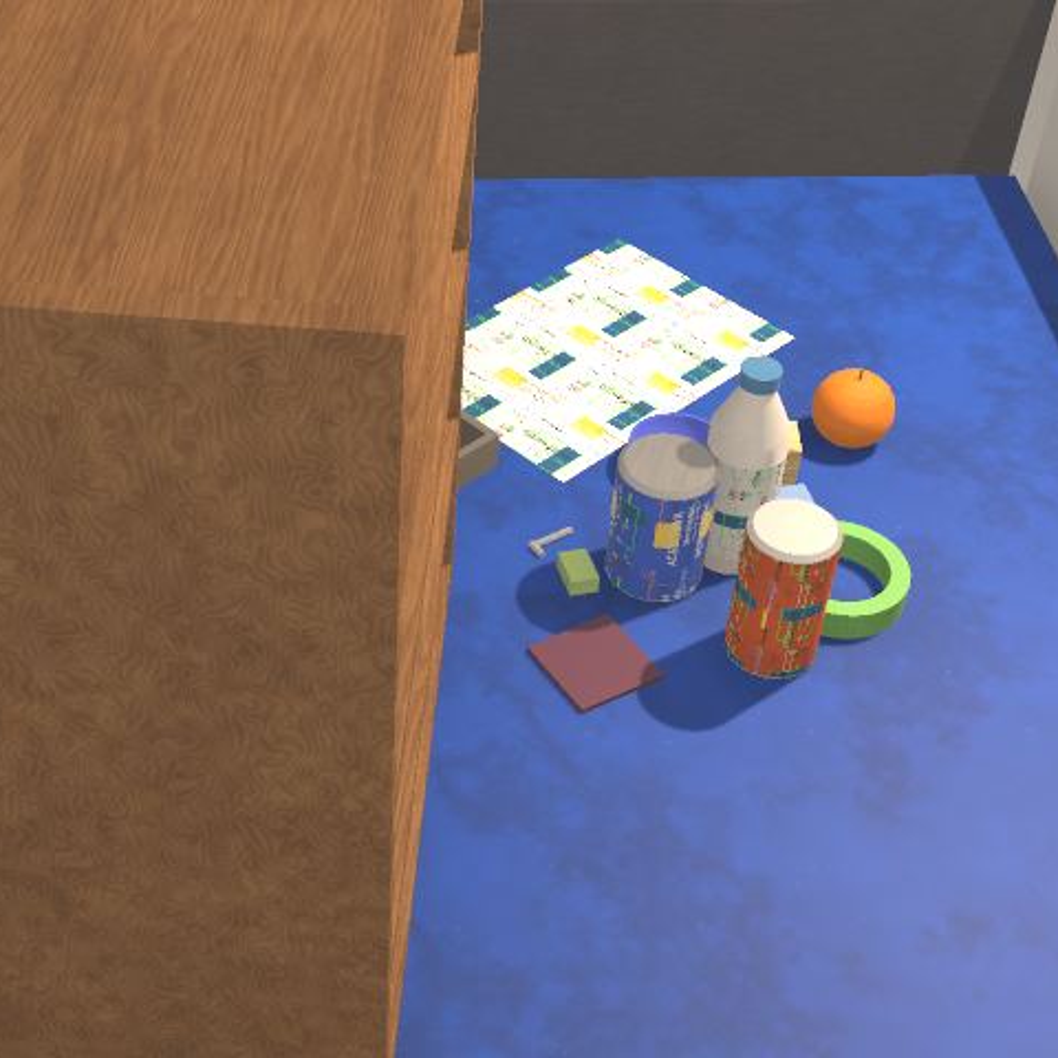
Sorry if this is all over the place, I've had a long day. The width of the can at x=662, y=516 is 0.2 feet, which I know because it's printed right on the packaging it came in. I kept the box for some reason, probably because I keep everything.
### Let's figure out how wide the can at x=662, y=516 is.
0.2 feet

